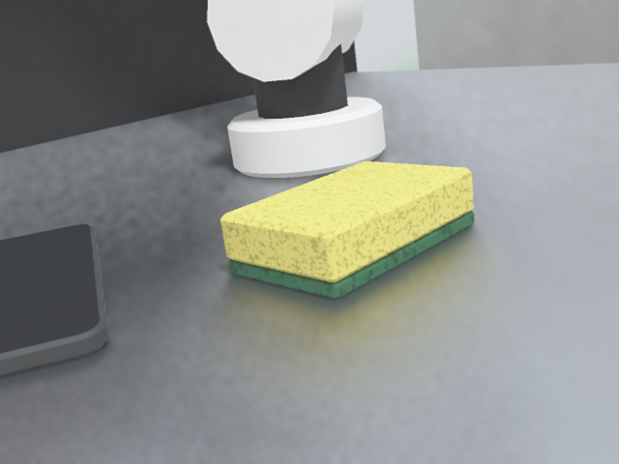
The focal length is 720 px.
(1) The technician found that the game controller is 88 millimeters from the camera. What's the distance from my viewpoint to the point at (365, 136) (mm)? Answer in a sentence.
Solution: The range from the camera to the point at (365, 136) is 464 millimeters.
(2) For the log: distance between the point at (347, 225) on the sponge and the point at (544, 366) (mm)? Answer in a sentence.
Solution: A straight line from the point at (347, 225) on the sponge to the point at (544, 366) would be 90 millimeters long.
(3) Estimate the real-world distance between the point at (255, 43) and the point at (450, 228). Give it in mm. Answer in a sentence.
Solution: As the crow flies, the point at (255, 43) to the point at (450, 228) is 200 millimeters.
